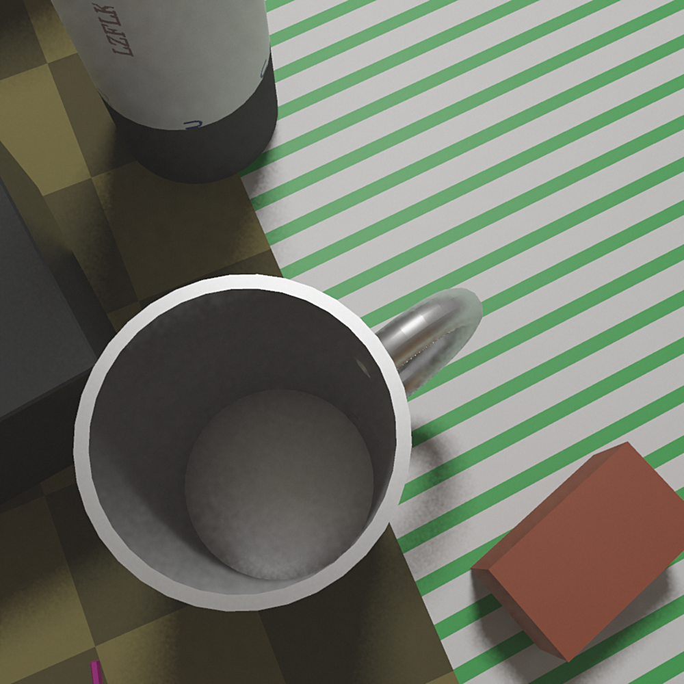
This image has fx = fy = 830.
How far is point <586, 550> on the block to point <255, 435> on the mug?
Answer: 0.11m
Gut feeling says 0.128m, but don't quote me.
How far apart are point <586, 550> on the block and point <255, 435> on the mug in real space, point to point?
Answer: 0.11m
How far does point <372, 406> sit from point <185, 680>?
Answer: 0.118m
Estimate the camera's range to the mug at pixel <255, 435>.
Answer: 0.278m
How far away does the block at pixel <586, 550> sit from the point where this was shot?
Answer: 0.24m
